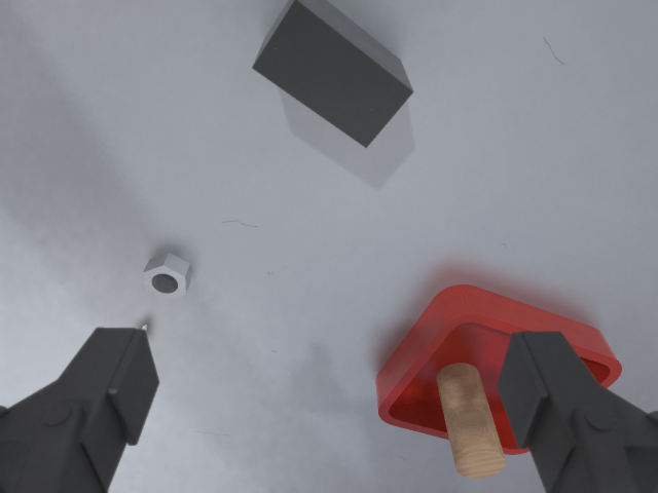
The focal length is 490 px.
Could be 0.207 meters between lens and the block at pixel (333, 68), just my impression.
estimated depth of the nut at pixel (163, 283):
0.319 meters
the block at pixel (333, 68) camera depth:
0.198 meters
